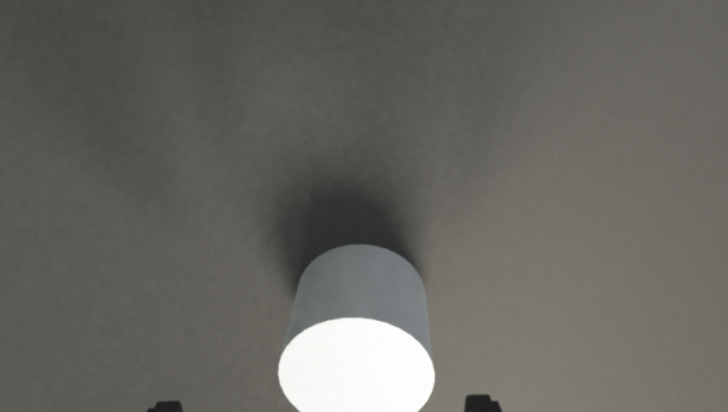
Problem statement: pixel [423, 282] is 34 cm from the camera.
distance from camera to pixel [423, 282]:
34 cm.
